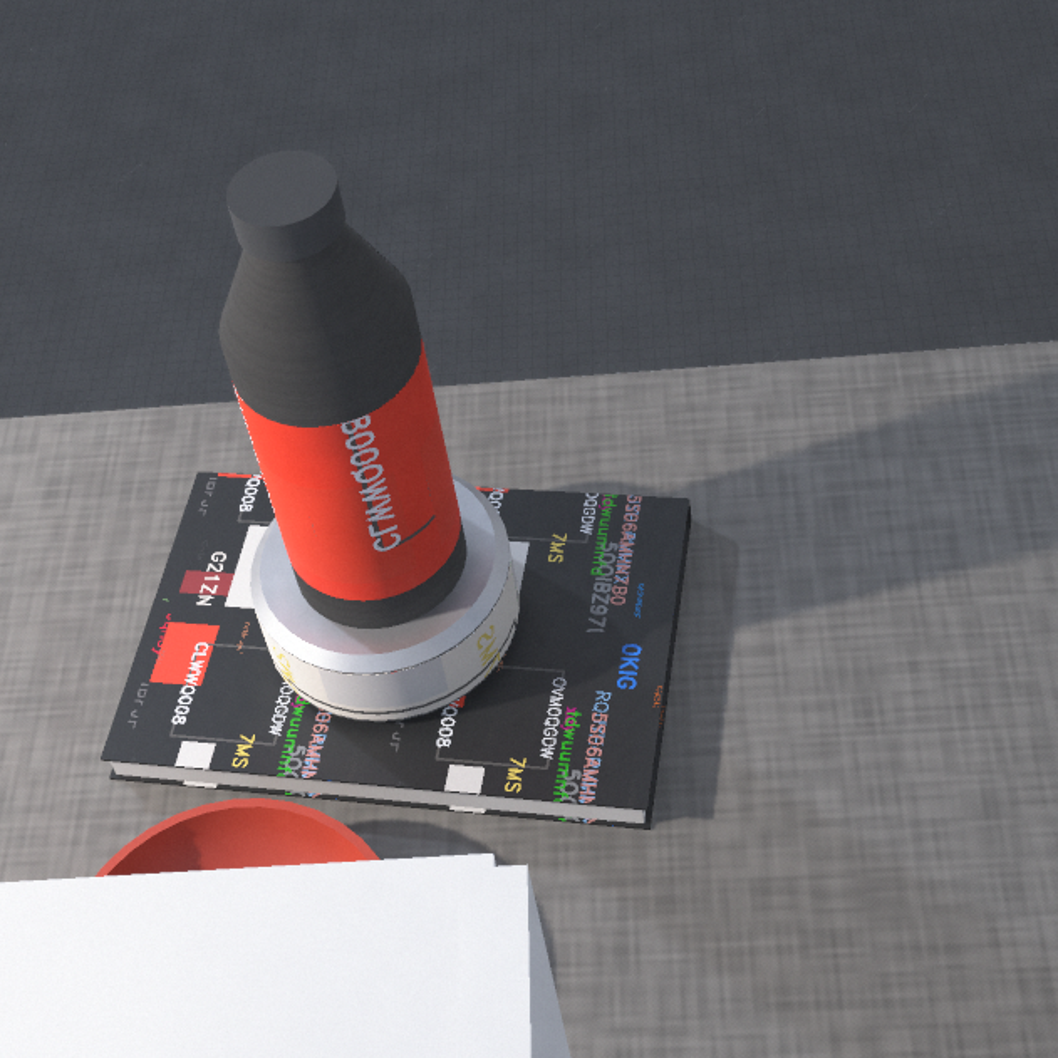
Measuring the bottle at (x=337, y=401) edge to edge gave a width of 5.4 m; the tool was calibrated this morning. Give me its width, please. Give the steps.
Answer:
5.4 m can't be right, so I'll go by the picture.
Depth ≈ 59.1 cm
Endpoints: (241, 412), (427, 366)
Apparent size = √((427 − 241)² + (412 − 366)²) = 192 px
Focal length ≈ 2070 px
Real size = depth × apparent size ÷ focal length = 59.1 × 192 ÷ 2070 = 5.5 cm
